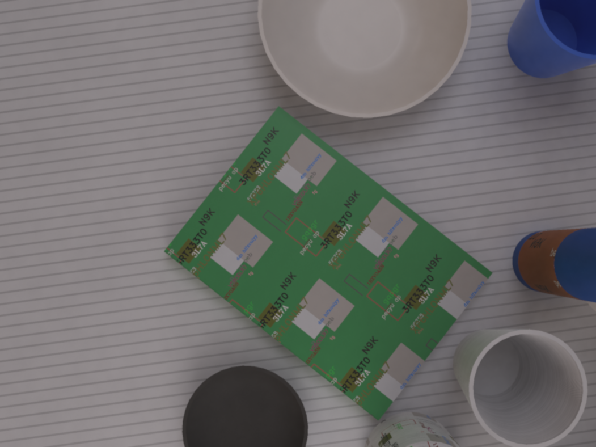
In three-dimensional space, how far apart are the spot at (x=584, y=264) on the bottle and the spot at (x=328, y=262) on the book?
193 mm
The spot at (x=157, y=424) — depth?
546 mm
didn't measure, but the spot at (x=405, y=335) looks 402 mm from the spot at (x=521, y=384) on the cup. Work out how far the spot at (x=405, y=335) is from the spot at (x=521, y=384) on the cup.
102 mm
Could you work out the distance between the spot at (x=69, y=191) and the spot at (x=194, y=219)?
112 mm
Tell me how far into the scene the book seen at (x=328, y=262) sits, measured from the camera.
534 mm
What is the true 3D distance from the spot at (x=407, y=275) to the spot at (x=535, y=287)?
101 mm
